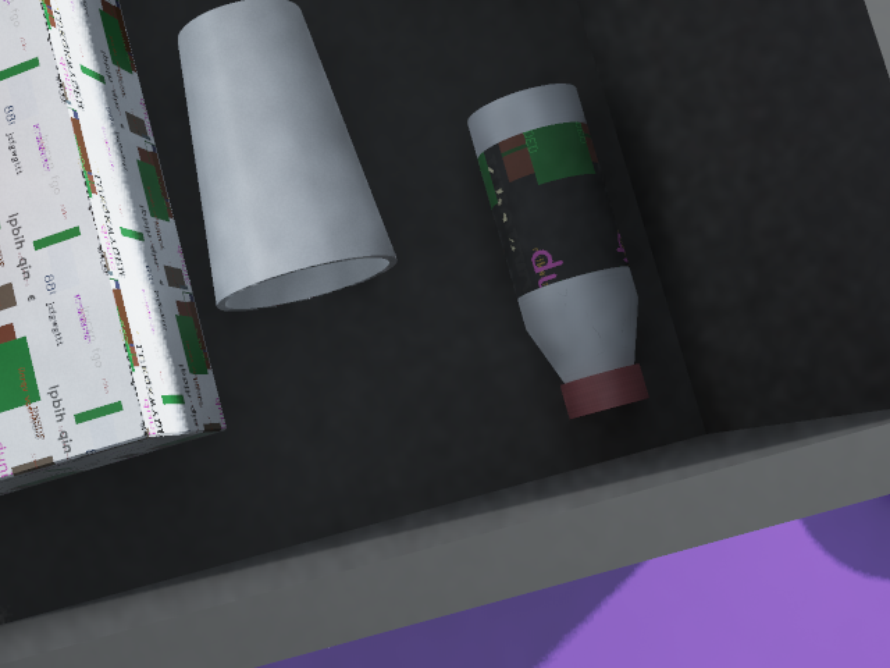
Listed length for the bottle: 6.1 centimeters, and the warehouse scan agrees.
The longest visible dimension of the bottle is 6.1 centimeters.
